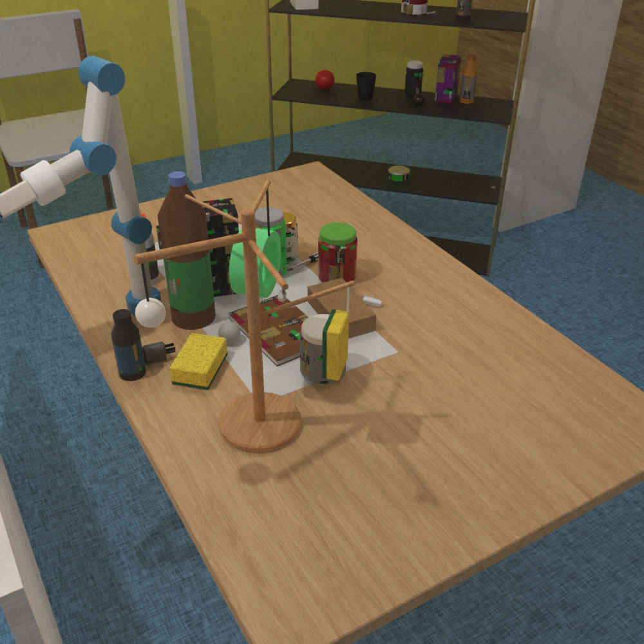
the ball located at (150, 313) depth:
0.979 m
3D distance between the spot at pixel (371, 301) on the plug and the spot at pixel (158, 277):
0.466 m
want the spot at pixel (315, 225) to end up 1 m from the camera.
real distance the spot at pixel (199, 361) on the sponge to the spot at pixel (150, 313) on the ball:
0.361 m
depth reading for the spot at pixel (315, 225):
1.823 m
